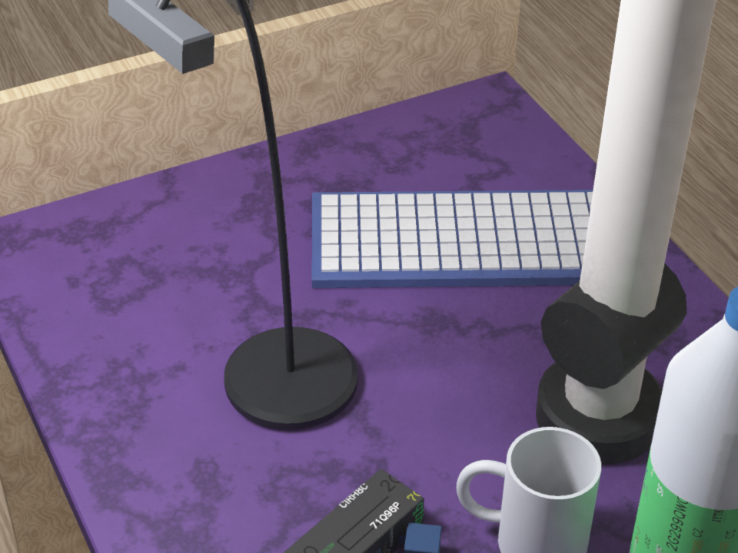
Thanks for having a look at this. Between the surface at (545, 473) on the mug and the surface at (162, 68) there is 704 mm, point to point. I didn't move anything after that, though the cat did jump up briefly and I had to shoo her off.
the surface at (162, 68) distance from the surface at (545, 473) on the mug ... 704 mm
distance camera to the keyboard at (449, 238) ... 1780 mm
